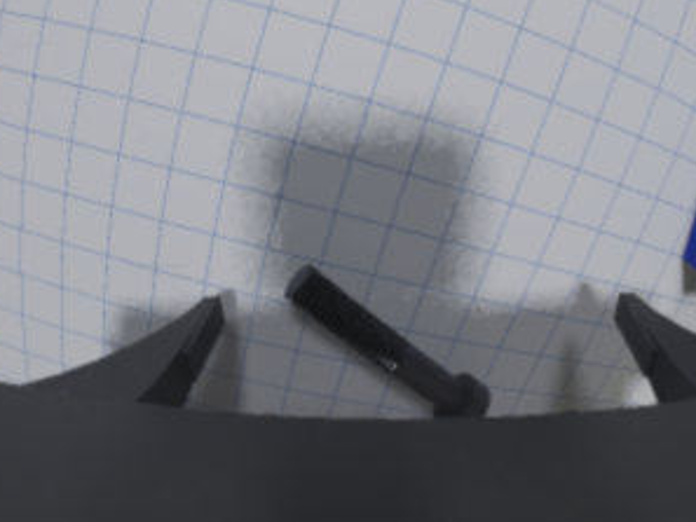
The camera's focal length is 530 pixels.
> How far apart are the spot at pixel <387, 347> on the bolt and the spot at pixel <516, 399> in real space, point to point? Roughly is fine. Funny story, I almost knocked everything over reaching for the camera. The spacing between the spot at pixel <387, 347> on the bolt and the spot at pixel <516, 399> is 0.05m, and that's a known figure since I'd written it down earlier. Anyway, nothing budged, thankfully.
0.05m
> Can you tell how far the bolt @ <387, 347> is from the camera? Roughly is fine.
0.12m
